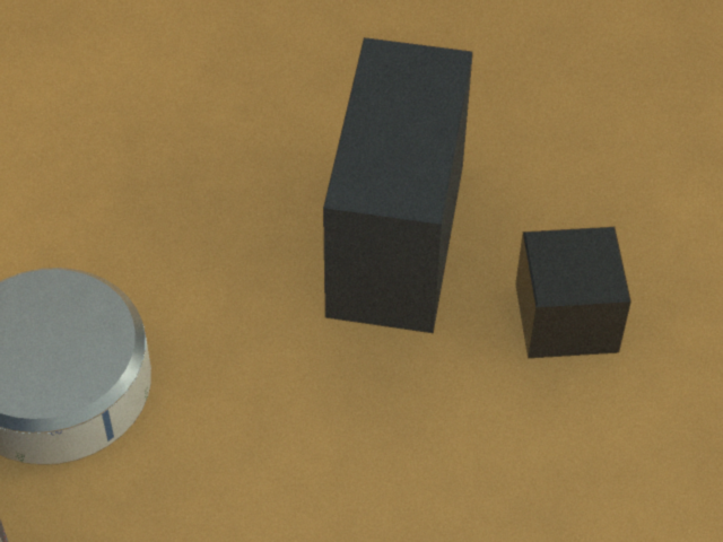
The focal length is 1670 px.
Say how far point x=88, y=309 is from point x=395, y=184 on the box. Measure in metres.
0.144 m.
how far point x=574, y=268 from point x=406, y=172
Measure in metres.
0.087 m.
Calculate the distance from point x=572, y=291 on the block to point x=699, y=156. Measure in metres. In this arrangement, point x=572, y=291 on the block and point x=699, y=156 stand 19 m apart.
That 19 m doesn't fit this picture. I'd estimate 0.143 m.
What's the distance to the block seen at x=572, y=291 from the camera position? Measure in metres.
0.721 m.
